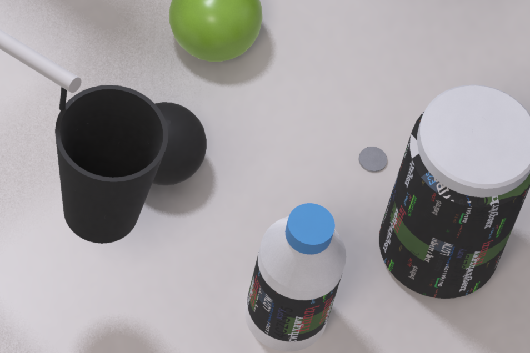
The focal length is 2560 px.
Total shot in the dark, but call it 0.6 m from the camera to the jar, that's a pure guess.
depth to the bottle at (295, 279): 1.6 m
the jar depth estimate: 1.6 m
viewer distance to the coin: 1.8 m
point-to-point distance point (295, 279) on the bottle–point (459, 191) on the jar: 0.1 m
